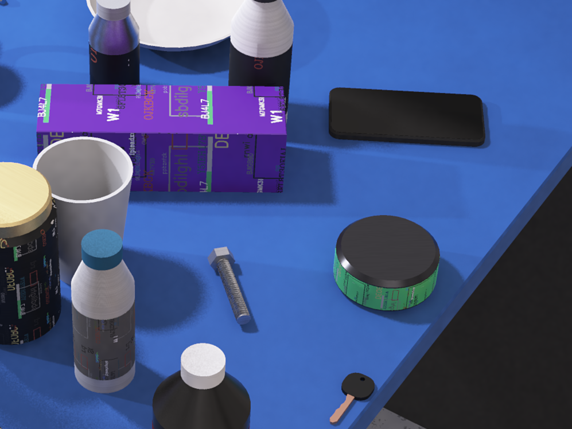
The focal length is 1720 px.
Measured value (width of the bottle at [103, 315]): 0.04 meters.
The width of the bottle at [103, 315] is 0.04 meters.
